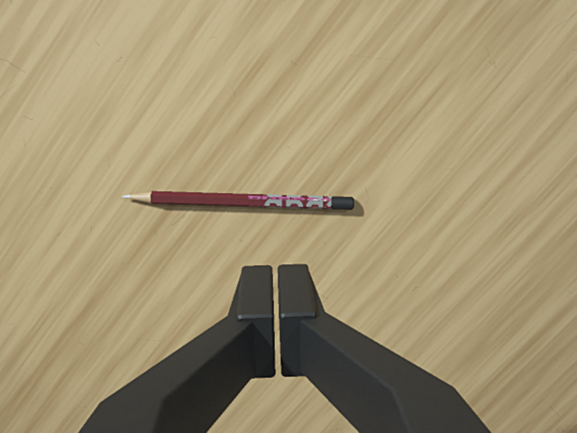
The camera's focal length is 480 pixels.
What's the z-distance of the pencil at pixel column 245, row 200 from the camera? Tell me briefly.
Looks like 27.2cm.

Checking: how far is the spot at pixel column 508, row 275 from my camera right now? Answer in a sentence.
The camera is 28.9cm from the spot at pixel column 508, row 275.

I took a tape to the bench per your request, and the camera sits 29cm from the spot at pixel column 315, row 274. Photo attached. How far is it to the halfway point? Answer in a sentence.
That comes to 14.5cm.

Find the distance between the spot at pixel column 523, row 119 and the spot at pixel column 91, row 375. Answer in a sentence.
I get 30.2cm.

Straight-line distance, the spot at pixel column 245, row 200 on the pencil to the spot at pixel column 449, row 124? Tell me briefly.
12.2cm

